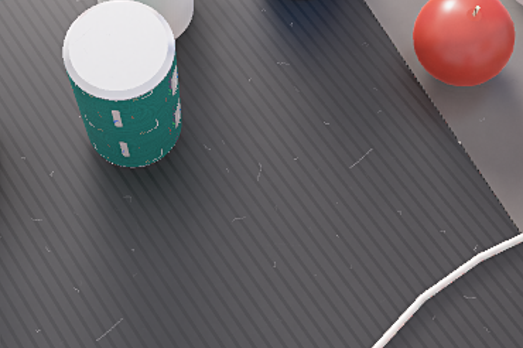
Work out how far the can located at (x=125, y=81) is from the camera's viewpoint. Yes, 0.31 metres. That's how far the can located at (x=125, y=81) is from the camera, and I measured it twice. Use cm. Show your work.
Depth ≈ 31.0 cm (given)
So the depth is 31.0 cm.
